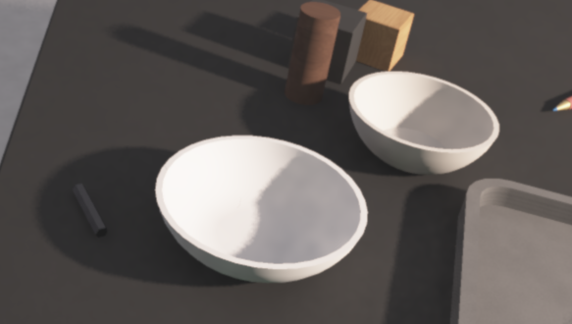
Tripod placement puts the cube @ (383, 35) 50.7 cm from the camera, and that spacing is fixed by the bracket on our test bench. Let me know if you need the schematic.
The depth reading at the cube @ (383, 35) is 50.7 cm.
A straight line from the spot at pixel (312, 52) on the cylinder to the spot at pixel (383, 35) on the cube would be 7.9 cm long.
